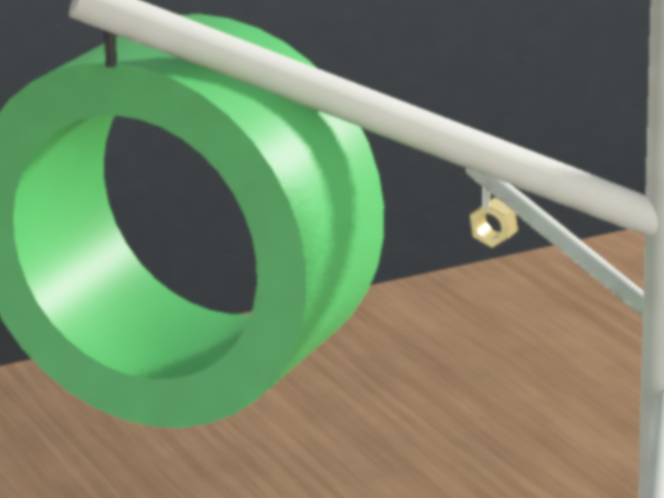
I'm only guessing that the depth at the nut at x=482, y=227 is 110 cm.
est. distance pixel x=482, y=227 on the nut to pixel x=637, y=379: 49 cm
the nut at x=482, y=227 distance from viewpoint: 76 cm
